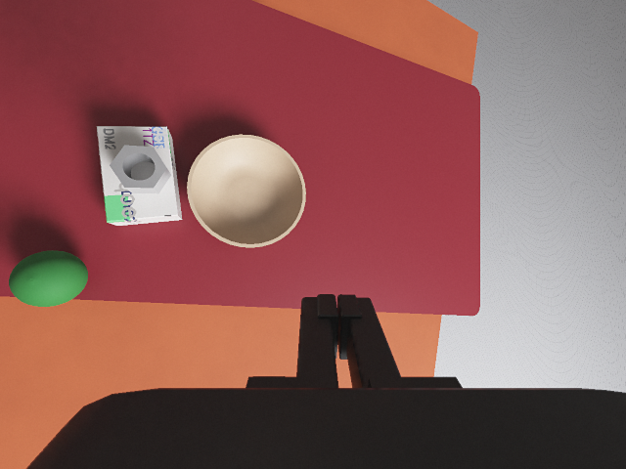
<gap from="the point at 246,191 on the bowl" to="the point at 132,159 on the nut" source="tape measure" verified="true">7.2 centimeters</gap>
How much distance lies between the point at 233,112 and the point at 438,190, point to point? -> It comes to 20.1 centimeters.
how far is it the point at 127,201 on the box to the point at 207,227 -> It comes to 4.9 centimeters.
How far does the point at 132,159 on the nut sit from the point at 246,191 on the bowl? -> That's given as 7.2 centimeters.
